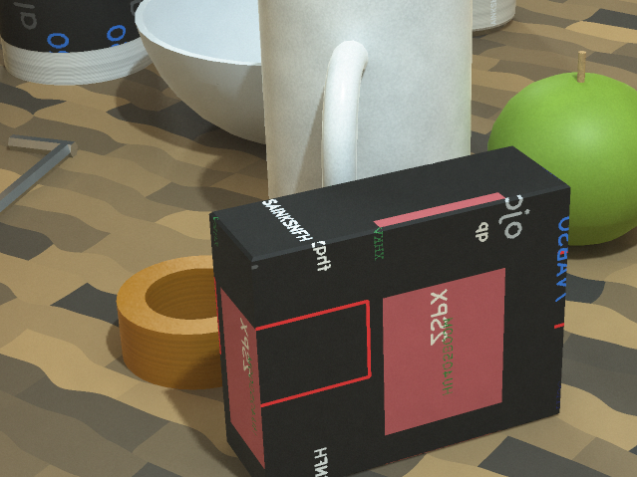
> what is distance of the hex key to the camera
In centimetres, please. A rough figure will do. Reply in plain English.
Roughly 58 cm from the viewpoint.
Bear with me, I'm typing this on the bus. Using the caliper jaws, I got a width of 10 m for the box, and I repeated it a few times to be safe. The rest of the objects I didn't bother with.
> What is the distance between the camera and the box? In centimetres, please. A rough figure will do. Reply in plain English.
Maybe 40 cm.
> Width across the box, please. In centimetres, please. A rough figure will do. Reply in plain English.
Roughly 10 cm. The 10 m figure must have the wrong number or unit.
